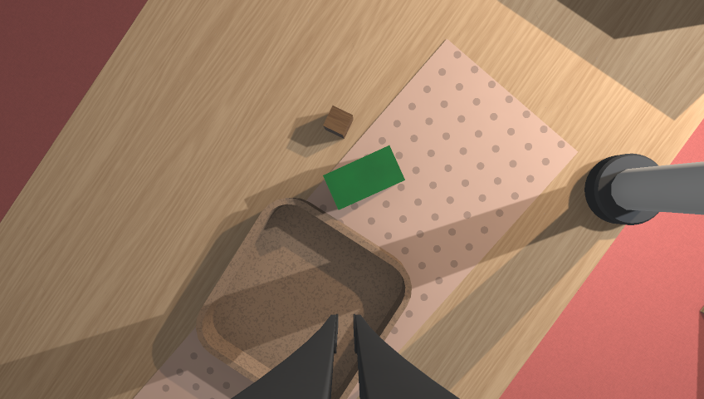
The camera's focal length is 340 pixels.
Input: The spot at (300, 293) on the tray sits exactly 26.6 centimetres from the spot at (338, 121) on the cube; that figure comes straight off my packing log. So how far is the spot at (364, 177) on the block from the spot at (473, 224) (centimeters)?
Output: 19.3
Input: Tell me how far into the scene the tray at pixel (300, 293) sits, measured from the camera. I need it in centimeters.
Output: 52.1
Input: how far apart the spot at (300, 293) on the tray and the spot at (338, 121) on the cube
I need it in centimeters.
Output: 26.6
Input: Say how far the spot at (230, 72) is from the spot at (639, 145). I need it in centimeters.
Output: 63.4
